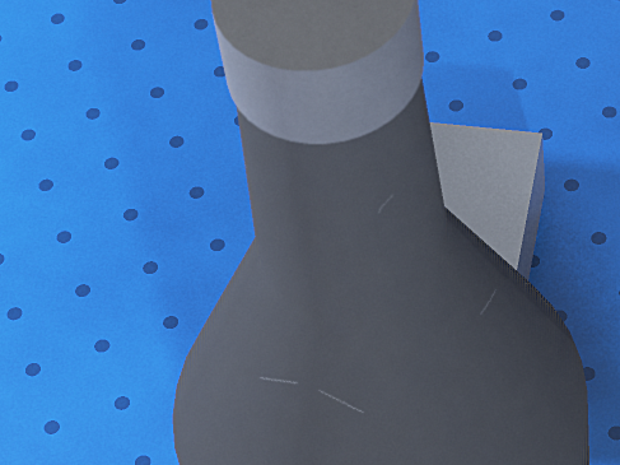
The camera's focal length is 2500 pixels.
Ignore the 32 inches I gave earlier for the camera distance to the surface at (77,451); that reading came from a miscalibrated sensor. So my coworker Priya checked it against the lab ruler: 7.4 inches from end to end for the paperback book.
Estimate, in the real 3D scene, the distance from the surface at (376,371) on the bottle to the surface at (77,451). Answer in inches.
11

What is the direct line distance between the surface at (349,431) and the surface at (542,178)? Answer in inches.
12

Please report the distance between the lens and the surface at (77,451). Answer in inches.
27

